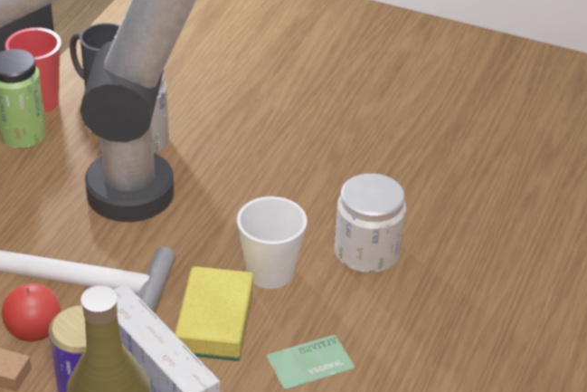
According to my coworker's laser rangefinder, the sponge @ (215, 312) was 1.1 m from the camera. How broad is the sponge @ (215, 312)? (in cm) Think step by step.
Distance: about 110.0 cm, as given
Edge pixels: (182, 306), (247, 319)
Apparent span = sqrt((247 - 182)^2 + (319 - 306)^2) = 66 px
Focal length: about 1270 px
Actual span = distance * apparent span / focal length = 110.0 * 66 / 1270 = 5.7 cm
